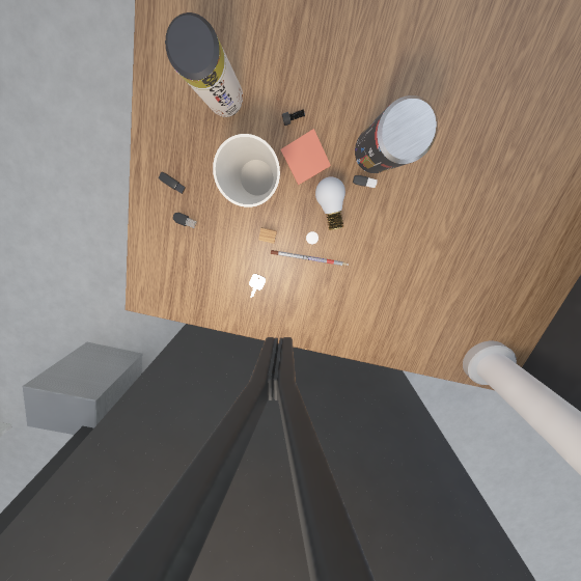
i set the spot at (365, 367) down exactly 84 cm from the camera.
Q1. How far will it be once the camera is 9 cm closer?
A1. That comes to 75 cm.

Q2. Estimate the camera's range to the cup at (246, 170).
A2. 36.6 cm.

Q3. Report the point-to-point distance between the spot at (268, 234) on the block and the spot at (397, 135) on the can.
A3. It comes to 20.2 cm.

